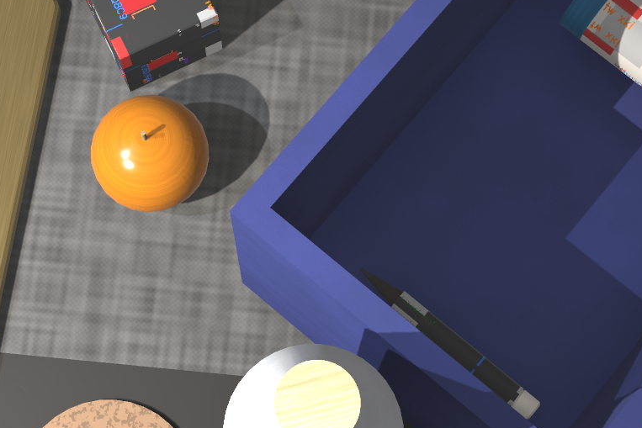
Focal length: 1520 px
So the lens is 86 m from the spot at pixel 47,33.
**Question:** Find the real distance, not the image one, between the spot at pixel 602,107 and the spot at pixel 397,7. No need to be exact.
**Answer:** About 13 cm.

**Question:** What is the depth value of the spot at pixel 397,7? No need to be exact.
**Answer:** About 88 cm.

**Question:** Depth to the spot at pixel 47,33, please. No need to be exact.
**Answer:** About 86 cm, going by the photo. Is 86 m a typo?

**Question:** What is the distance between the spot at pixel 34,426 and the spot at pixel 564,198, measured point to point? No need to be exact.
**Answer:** About 32 cm.

